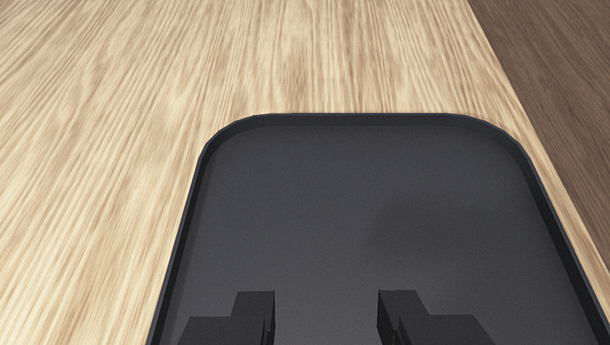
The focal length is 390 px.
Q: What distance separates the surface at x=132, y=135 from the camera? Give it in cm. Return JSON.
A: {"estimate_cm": 35}
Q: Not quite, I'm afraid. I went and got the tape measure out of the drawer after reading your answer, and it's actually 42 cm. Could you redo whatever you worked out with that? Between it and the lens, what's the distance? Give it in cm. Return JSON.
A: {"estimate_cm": 42}
